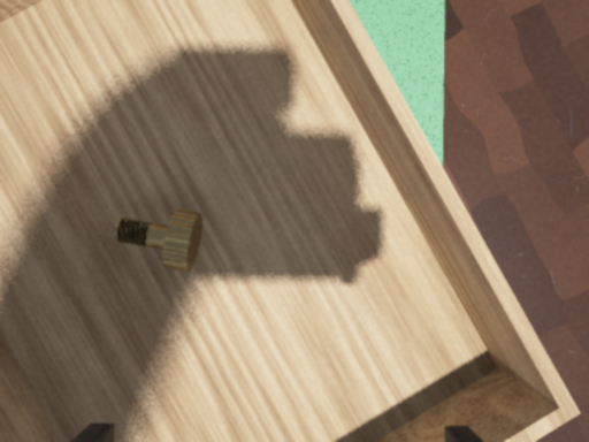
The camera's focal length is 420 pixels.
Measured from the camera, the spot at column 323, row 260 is 22 cm away.
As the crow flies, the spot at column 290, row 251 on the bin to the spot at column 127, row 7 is 15 cm.
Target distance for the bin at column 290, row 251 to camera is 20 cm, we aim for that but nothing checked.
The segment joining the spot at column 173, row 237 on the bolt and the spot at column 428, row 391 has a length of 15 cm.
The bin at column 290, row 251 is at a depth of 22 cm.
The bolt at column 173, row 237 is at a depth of 18 cm.
